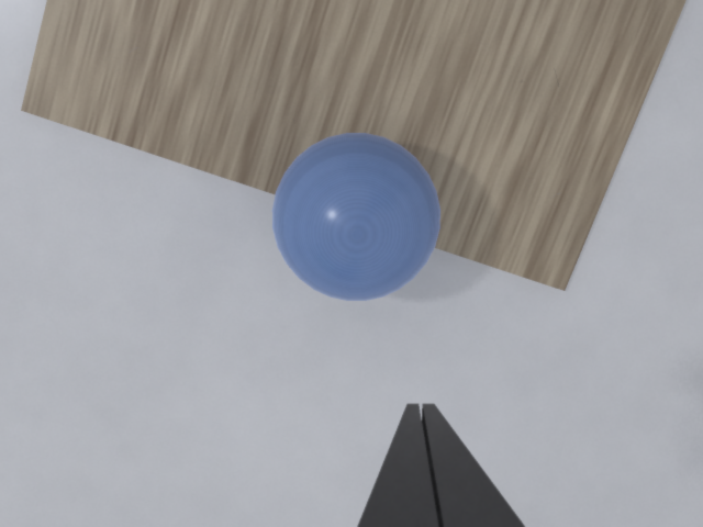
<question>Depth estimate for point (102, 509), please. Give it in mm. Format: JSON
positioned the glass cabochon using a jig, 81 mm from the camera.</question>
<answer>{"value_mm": 388}</answer>
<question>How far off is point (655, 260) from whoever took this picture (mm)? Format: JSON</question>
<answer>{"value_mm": 359}</answer>
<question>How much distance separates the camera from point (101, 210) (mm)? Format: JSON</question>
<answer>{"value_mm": 352}</answer>
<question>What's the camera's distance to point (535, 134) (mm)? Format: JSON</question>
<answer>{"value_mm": 342}</answer>
